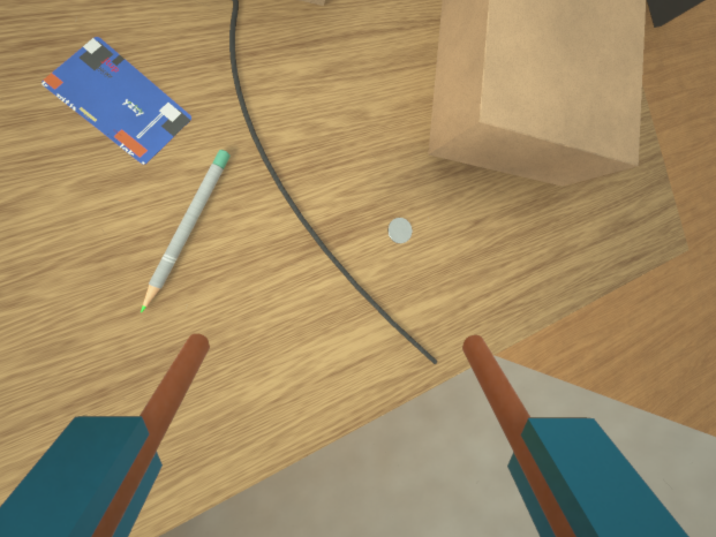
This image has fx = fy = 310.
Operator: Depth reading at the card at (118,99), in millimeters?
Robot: About 216 mm.
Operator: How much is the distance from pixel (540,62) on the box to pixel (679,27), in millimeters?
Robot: About 2470 mm.
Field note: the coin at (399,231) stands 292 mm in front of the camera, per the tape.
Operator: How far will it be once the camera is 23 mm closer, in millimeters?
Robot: 269 mm.
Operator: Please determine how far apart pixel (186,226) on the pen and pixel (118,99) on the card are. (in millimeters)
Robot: About 108 mm.
